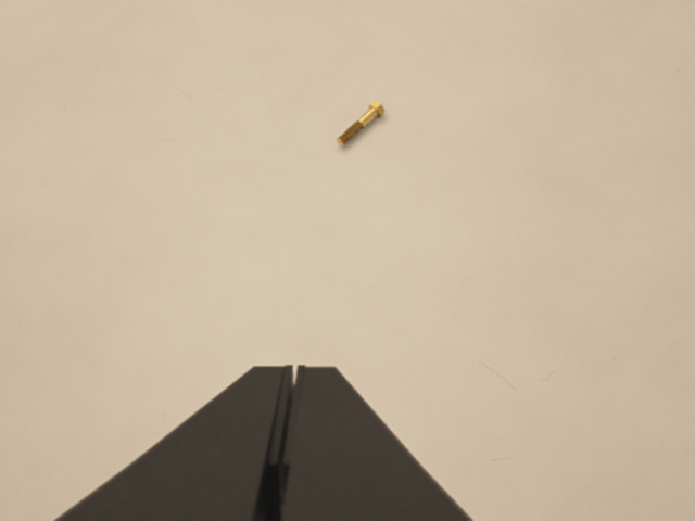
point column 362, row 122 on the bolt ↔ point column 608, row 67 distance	0.1 m
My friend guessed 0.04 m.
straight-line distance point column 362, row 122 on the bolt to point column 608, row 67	0.1 m
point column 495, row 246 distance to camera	0.24 m
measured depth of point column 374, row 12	0.31 m
